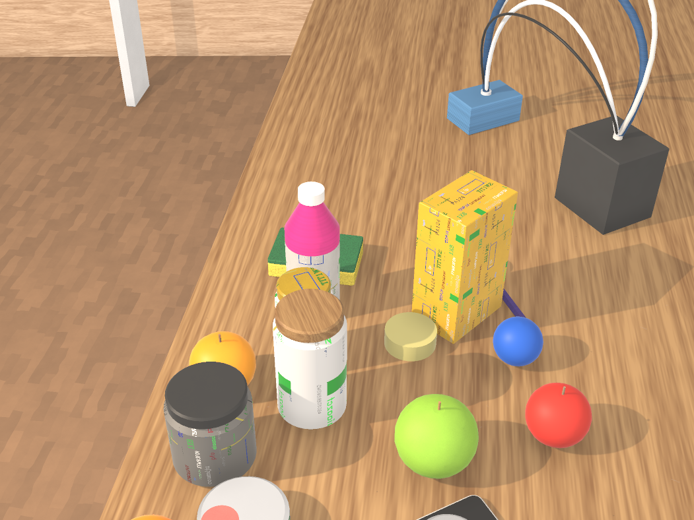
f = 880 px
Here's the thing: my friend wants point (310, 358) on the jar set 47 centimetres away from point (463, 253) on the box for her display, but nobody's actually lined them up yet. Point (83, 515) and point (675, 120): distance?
About 135.3 centimetres.

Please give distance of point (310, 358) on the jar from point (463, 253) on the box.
About 21.3 centimetres apart.

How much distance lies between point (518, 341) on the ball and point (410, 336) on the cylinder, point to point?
Just about 12.4 centimetres.

